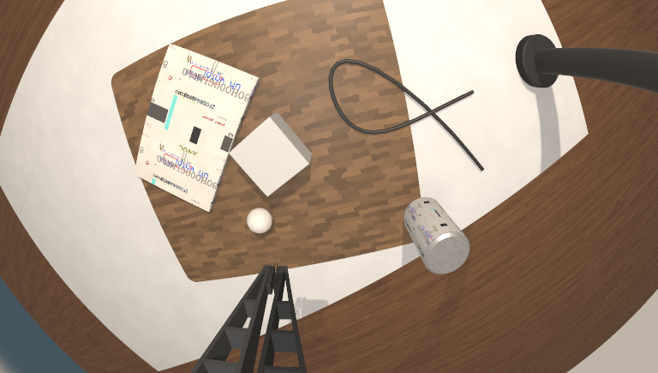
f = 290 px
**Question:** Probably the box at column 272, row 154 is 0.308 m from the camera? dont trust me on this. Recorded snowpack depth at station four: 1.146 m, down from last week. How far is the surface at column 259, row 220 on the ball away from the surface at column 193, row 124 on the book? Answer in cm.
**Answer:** about 17.5 centimetres

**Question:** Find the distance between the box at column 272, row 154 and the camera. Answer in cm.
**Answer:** about 35.8 centimetres

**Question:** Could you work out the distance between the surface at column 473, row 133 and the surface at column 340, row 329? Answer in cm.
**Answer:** about 173.1 centimetres

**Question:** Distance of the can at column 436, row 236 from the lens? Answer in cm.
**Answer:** about 33.7 centimetres

